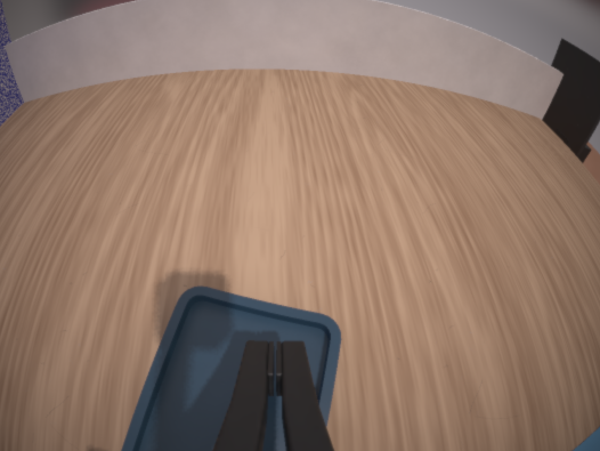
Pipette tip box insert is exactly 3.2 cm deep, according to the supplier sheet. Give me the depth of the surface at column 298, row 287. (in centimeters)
Estimated at 16.3 cm.

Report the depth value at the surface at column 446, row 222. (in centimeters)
It's roughly 20.9 cm from the lens.

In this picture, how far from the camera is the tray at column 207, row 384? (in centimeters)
Somewhere near 11.9 cm.

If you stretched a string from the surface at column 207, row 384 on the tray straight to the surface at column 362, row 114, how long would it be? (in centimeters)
It comes to 29.8 cm.

